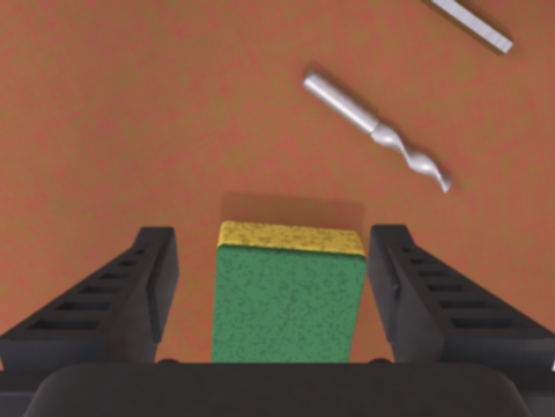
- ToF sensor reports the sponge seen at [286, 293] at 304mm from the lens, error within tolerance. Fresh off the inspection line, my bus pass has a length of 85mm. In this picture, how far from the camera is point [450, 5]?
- 263mm
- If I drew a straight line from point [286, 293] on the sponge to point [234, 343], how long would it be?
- 48mm
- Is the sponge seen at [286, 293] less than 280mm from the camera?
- no
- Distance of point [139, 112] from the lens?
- 293mm
